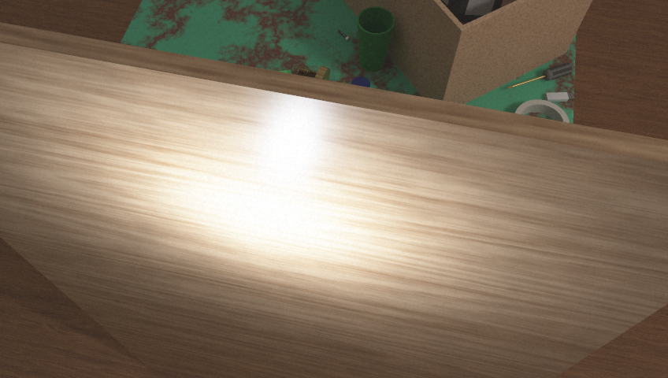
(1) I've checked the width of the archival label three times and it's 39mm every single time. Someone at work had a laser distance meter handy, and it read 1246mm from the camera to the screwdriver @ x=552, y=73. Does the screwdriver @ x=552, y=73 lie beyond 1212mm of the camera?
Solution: Yes.
